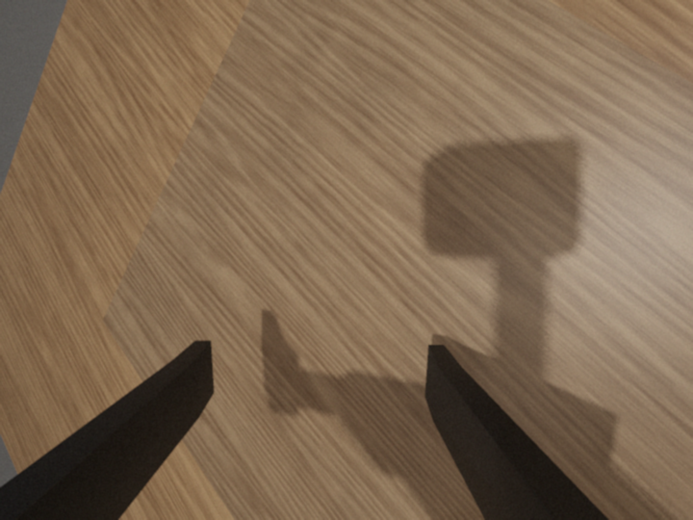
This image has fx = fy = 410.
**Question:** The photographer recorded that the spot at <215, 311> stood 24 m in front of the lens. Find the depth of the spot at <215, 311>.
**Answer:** 24 m can't be right. It looks like about 24.5 cm.

